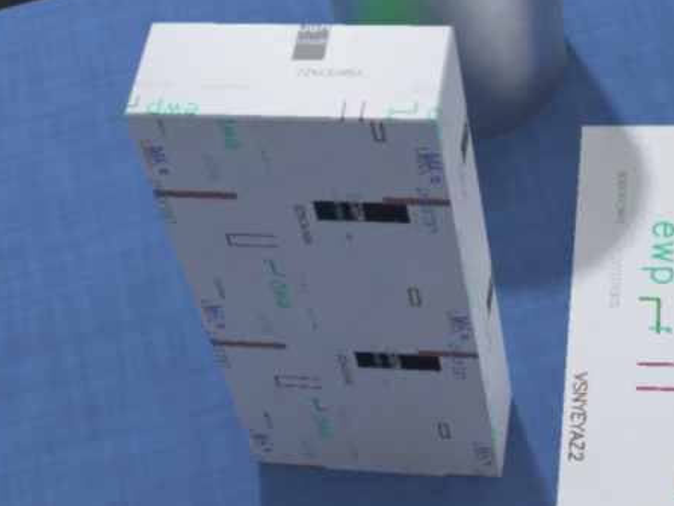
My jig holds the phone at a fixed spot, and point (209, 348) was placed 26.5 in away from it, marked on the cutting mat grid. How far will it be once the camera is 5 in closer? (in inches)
21.5 in
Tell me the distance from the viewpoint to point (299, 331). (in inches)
22.2 in
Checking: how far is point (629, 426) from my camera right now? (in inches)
24.6 in
